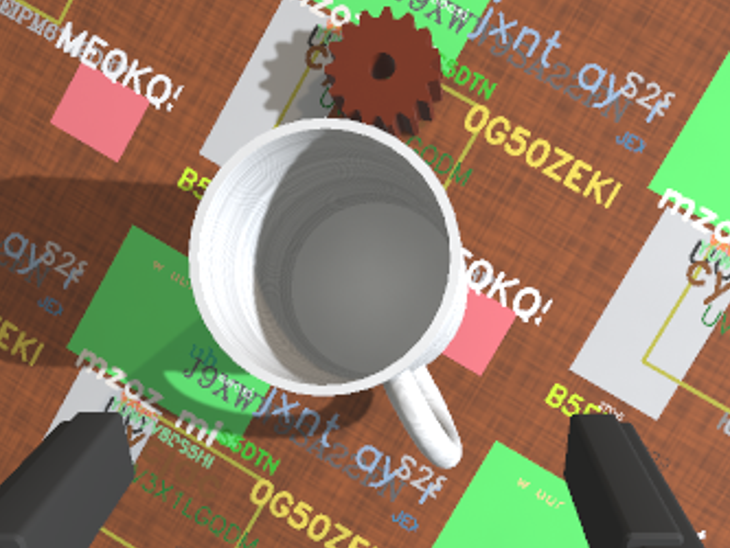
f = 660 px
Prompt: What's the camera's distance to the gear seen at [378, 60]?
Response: 287 millimetres

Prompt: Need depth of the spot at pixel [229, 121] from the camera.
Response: 314 millimetres

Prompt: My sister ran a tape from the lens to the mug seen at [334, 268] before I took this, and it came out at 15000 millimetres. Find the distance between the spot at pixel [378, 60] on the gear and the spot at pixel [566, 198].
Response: 96 millimetres

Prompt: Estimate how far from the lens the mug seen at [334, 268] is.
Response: That 15000 millimetres doesn't fit this picture. I'd estimate 294 millimetres.

